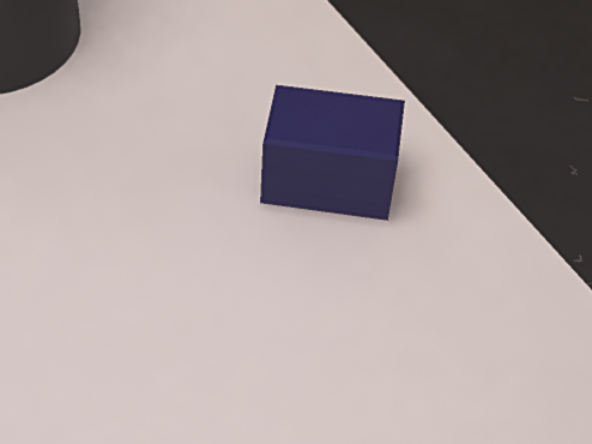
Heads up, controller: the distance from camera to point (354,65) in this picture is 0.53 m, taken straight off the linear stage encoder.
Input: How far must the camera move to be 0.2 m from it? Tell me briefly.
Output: That comes to 0.33 m.
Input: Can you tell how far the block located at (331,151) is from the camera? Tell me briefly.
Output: 0.442 m.
